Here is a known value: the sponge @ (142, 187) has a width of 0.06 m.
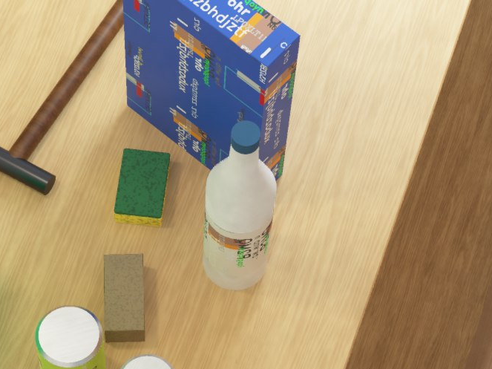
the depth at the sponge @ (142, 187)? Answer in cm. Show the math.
True size ~ 6.0 cm (from the question)
Opposite edges: (118, 184), (165, 190)
Apparent size = sqrt((165 - 118)**2 + (190 - 184)**2) = 47 px
Focal length ~ 1680 px
Distance = focal length * true size / apparent size = 1680 * 6.0 / 47 = 214.5 cm
